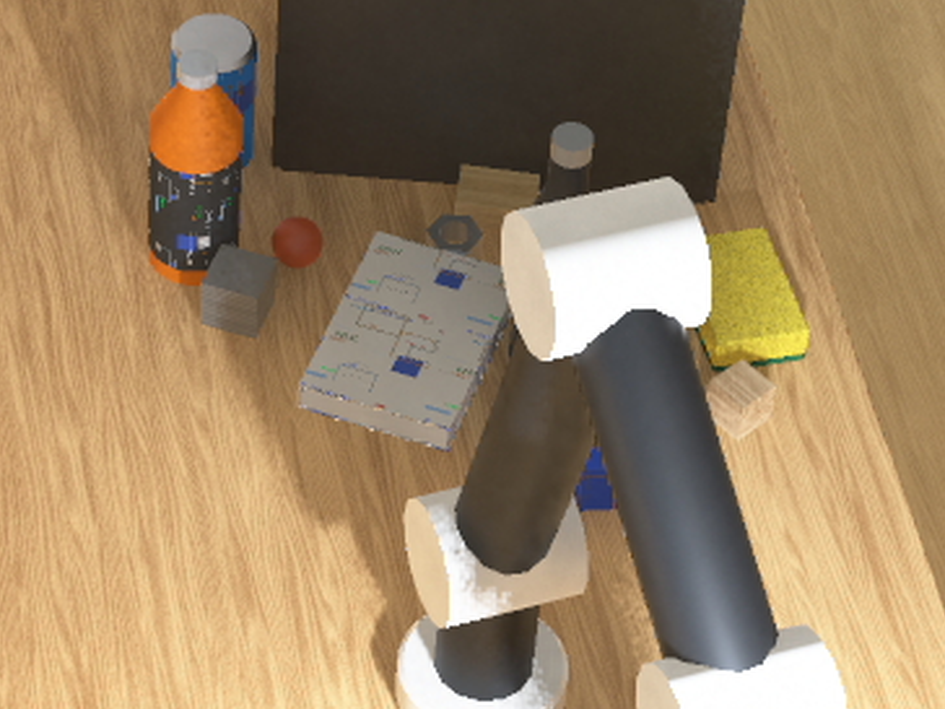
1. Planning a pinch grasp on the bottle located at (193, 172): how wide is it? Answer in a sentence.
For the bottle located at (193, 172), the width is 0.07 meters.
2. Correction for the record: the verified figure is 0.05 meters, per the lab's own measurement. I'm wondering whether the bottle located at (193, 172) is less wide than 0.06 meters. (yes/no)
Yes
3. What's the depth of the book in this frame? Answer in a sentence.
The range from the camera to the book is 2.38 meters.
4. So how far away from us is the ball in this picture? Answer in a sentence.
Measured from the camera, the ball is 2.42 meters away.
